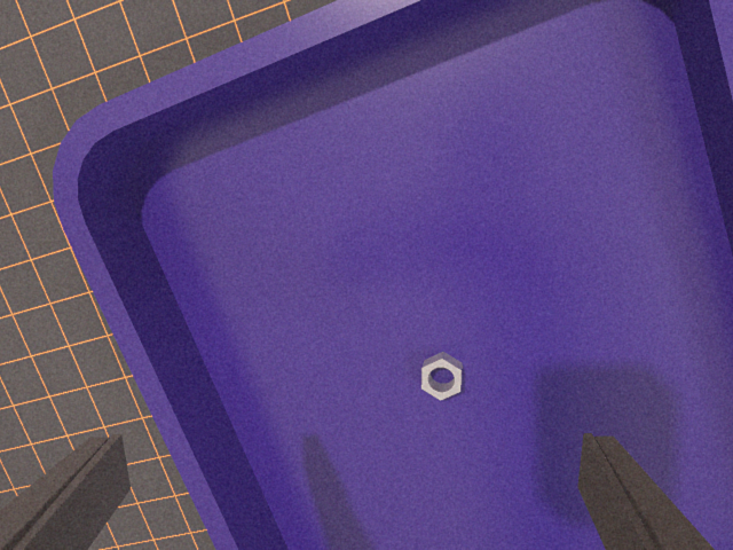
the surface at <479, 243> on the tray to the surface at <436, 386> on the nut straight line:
5 cm
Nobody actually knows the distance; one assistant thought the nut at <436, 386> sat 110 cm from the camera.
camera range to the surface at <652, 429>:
18 cm
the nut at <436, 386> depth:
19 cm
